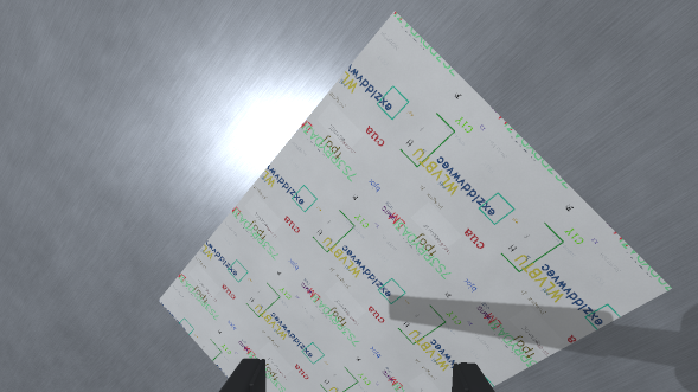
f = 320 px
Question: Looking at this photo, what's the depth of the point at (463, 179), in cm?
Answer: 18.5 cm

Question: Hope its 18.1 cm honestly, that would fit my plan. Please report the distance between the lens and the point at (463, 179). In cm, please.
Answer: 18.5 cm

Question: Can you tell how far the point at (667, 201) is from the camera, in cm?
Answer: 15.6 cm

